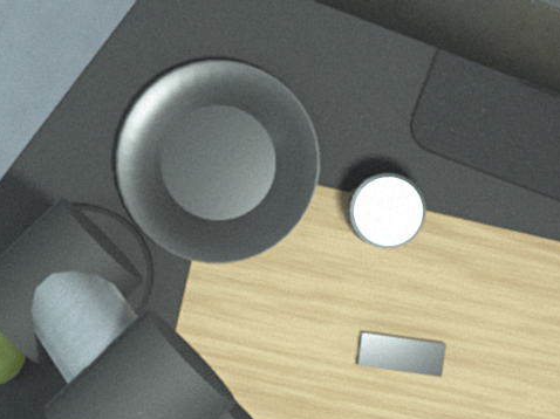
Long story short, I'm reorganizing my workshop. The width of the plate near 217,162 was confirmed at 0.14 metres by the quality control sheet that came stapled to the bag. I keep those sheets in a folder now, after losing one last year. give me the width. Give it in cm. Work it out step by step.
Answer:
Real span ~ 14.0 cm, as given
Answer: 14.0 cm
